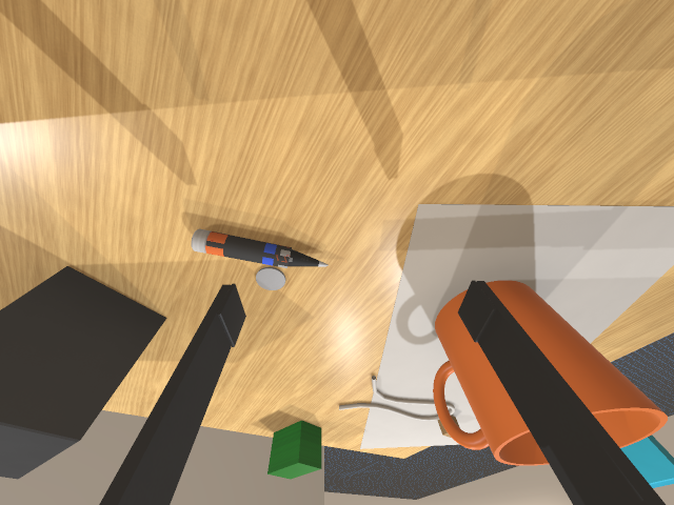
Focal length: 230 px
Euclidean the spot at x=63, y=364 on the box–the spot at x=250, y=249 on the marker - 12.5 centimetres
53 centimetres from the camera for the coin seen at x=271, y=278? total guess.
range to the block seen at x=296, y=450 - 29.5 centimetres
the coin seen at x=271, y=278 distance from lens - 17.3 centimetres
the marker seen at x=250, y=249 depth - 14.5 centimetres
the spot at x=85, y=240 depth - 15.1 centimetres
